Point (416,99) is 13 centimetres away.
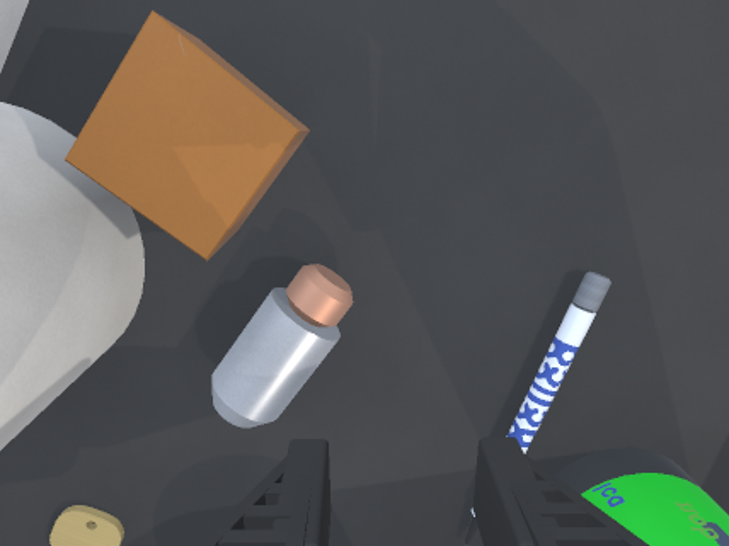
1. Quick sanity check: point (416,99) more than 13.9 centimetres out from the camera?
no
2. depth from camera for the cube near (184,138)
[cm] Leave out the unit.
9.9
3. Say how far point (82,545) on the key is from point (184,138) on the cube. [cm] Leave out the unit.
14.1
